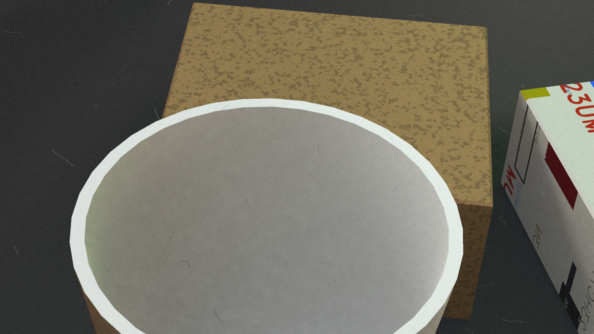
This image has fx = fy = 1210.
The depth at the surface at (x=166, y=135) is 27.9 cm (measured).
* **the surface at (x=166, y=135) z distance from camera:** 27.9 cm
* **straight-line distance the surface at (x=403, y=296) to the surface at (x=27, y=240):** 14.2 cm
